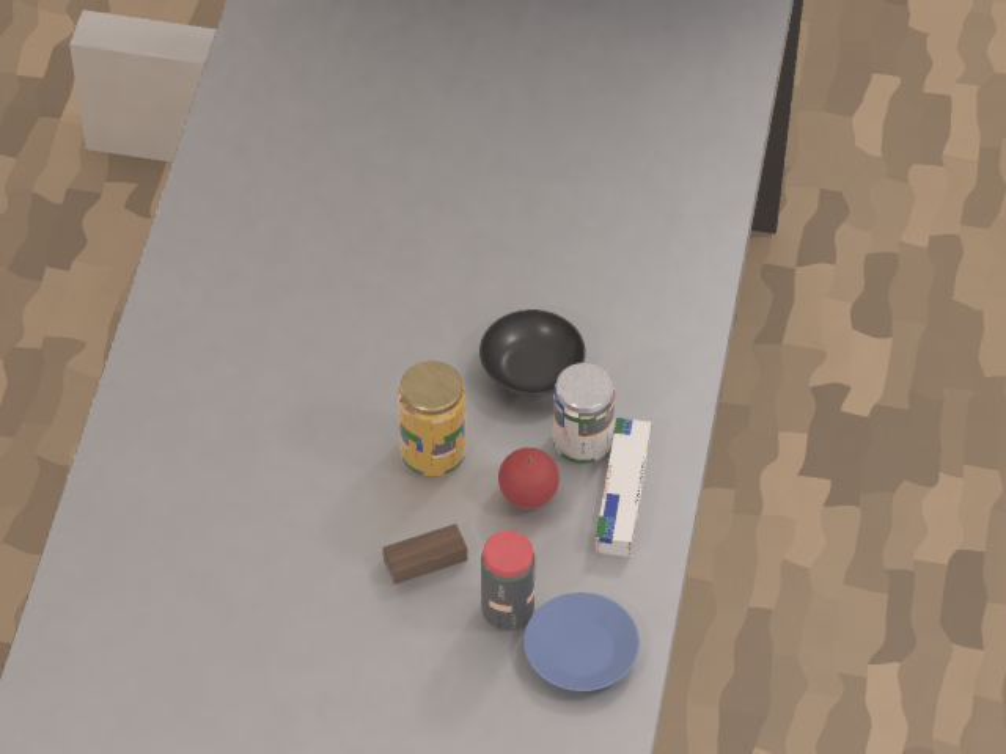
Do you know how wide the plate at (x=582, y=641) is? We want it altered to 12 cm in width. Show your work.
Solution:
Distance ≈ 404.8 cm
Edges: (524, 641), (638, 641)
Apparent size = 638 - 524 = 114 px
Focal length ≈ 3130 px
True size = distance * apparent size / focal length = 404.8 * 114 / 3130 = 14.7 cm
